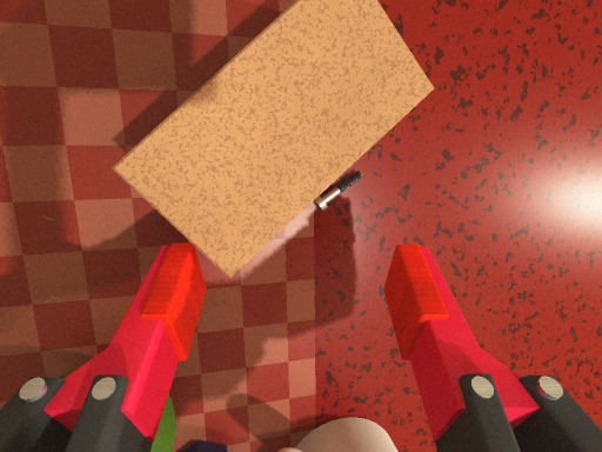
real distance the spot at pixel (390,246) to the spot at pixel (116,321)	13 centimetres.
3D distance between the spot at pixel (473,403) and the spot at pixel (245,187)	8 centimetres.
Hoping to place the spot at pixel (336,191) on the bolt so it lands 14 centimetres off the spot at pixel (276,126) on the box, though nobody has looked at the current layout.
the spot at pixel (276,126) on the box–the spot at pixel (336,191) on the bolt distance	6 centimetres.
